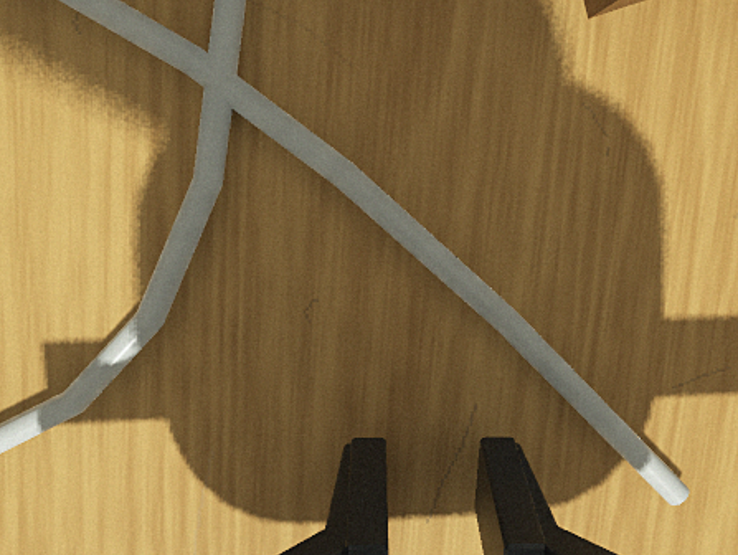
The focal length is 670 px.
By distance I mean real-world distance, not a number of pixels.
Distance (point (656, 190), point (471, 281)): 3.7 cm
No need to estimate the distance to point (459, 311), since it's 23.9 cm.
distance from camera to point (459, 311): 23.9 cm
